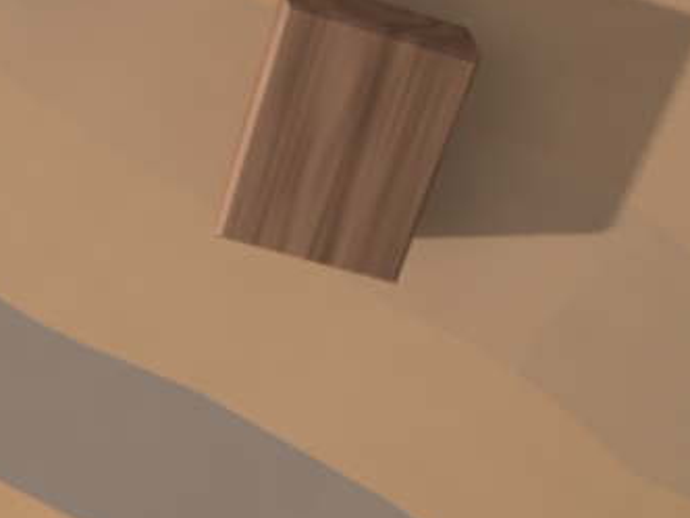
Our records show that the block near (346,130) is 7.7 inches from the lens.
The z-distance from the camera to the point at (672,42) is 8.3 inches.
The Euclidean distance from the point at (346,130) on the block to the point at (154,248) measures 2 inches.
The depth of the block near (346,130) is 7.7 inches.
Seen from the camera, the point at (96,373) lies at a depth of 9.4 inches.
